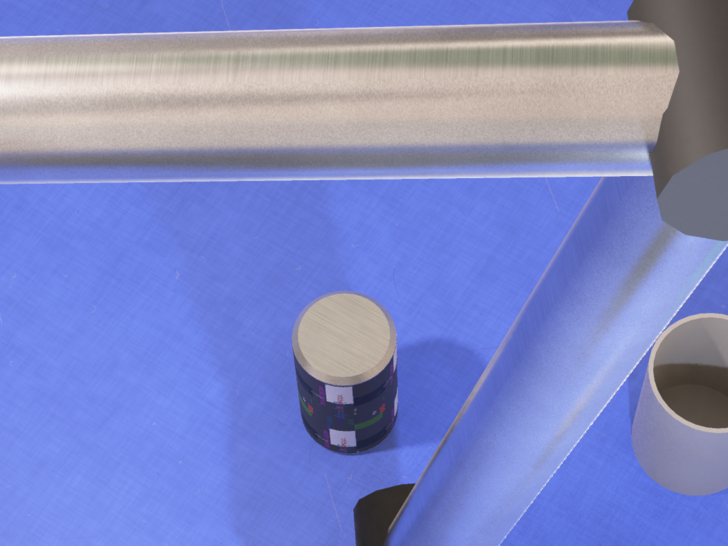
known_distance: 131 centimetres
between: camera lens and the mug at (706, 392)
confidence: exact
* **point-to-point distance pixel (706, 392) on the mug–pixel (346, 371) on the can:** 26 centimetres.
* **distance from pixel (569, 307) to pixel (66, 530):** 58 centimetres.
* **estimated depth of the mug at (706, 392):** 131 centimetres.
